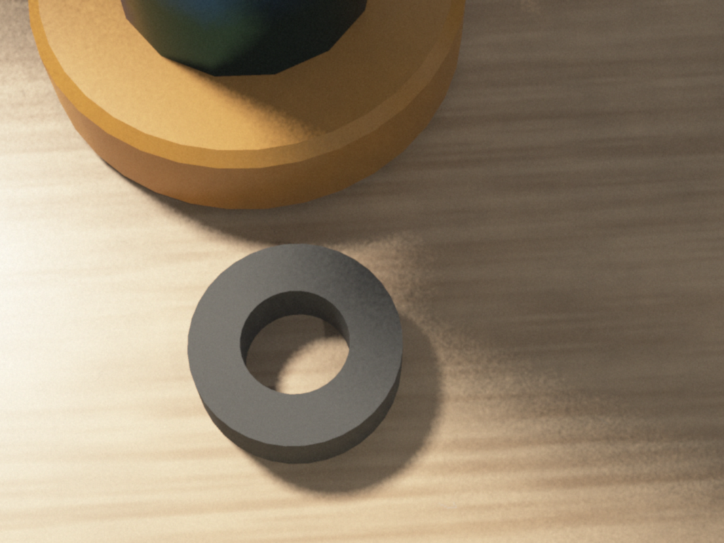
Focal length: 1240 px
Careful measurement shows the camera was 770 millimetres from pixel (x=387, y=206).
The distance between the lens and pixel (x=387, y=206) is 770 millimetres.
